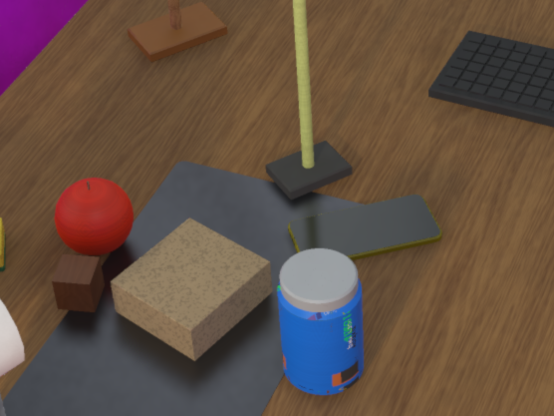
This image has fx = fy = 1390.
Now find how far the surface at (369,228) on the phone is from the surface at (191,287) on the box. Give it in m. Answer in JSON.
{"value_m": 0.21}
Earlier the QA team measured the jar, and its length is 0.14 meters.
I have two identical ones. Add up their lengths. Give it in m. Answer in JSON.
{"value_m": 0.28}
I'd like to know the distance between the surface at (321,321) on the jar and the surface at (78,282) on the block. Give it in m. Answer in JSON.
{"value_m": 0.28}
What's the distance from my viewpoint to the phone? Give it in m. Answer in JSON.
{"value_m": 1.47}
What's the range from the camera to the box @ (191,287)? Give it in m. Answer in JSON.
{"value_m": 1.38}
